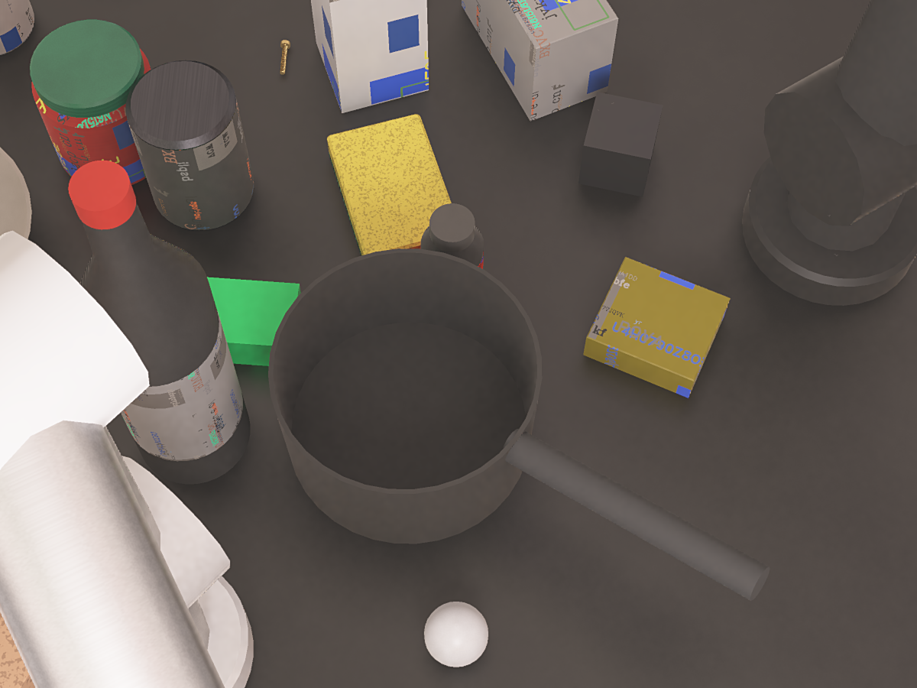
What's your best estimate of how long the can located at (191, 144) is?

12.5 centimeters

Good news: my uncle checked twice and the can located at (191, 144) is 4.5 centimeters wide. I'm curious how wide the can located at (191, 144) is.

4.5 centimeters

